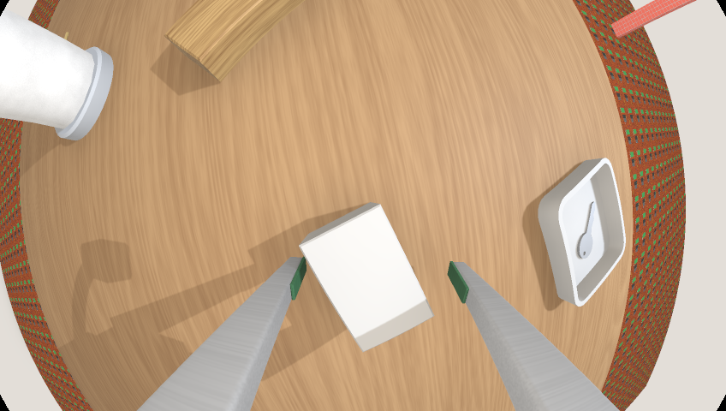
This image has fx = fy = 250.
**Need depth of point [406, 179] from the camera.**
approx. 15.2 centimetres

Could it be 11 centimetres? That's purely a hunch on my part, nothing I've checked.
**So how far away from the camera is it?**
approx. 15.2 centimetres

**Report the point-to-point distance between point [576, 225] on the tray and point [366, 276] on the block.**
approx. 19 centimetres

